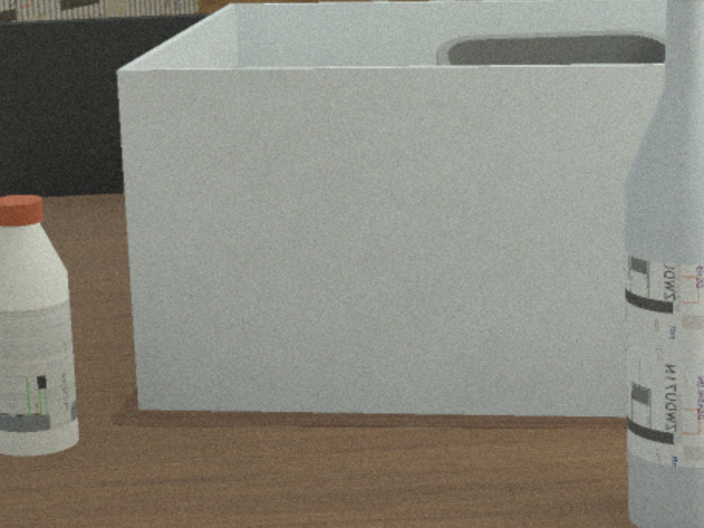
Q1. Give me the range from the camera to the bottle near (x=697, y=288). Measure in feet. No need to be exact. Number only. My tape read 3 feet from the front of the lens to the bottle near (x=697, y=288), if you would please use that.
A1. 3

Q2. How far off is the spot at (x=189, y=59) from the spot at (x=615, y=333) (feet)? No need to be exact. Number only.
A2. 1

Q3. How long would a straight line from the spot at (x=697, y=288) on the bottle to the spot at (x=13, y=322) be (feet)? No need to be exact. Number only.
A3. 1

